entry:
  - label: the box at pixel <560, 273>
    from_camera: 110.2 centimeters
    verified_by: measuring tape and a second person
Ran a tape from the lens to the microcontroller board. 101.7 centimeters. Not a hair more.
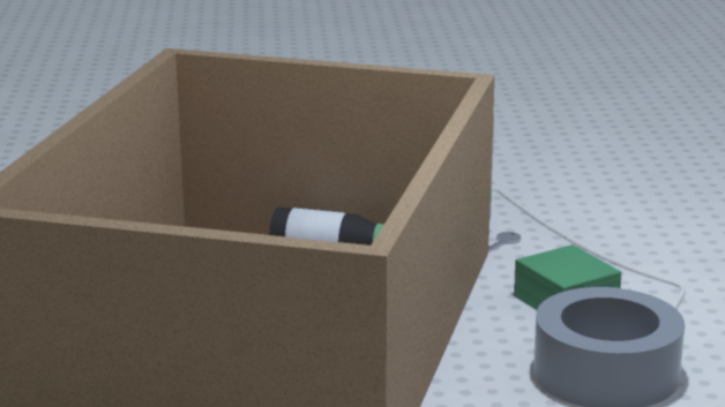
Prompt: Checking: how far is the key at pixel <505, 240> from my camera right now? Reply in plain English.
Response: It's 123 centimeters away.

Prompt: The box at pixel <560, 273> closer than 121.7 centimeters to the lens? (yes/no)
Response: Yes.

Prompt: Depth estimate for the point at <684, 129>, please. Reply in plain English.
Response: The depth is 149.3 centimeters.

